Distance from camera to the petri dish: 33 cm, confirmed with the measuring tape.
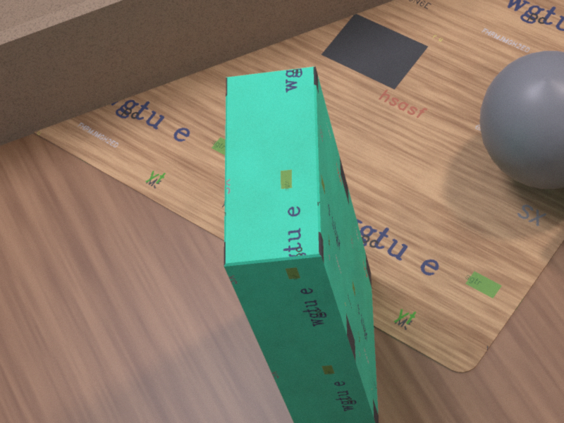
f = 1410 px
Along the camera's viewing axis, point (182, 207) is 73.4 cm out.
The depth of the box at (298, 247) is 50.9 cm.
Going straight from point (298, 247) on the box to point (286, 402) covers 12.6 cm.
